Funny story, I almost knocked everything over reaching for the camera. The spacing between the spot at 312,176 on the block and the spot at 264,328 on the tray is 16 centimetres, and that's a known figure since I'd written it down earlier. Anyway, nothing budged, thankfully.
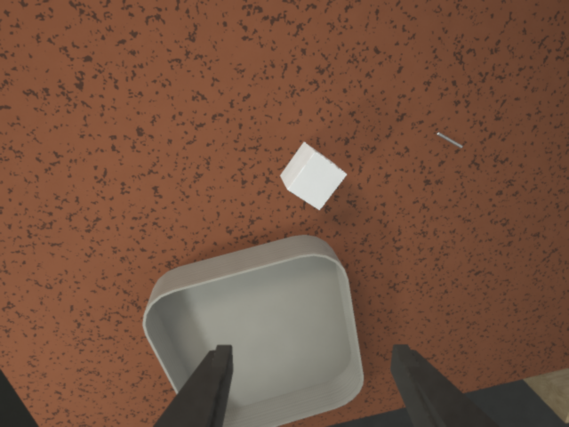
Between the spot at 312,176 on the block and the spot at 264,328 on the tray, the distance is 16 centimetres.
